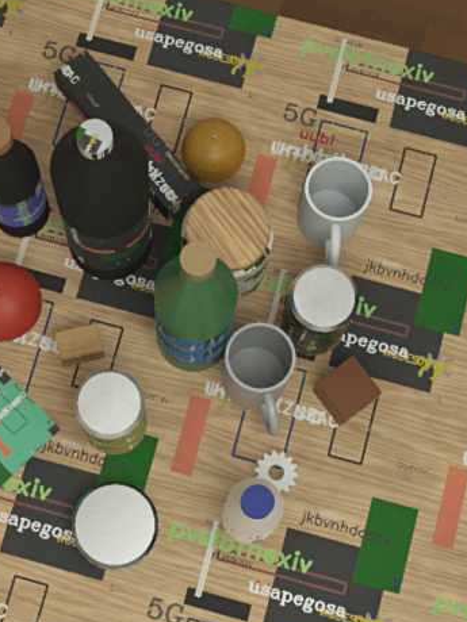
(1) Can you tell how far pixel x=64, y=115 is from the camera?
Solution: 1498 millimetres
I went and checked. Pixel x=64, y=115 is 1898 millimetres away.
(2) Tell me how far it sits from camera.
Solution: 1898 millimetres
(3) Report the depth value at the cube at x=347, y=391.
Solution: 1767 millimetres
